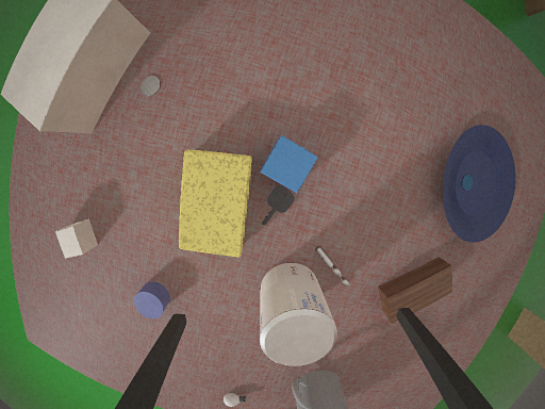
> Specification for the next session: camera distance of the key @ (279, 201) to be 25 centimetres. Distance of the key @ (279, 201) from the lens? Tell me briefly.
30.1 centimetres or so.
